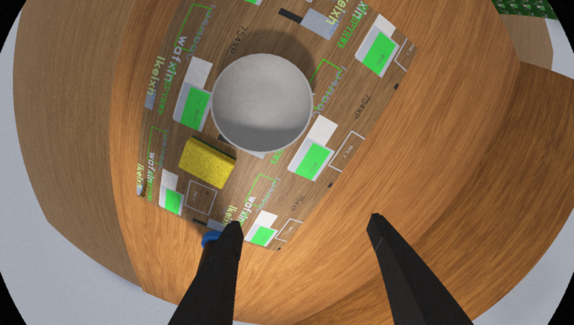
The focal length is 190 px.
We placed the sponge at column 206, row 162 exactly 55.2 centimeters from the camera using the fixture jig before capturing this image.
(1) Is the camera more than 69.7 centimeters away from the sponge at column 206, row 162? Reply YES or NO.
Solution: NO
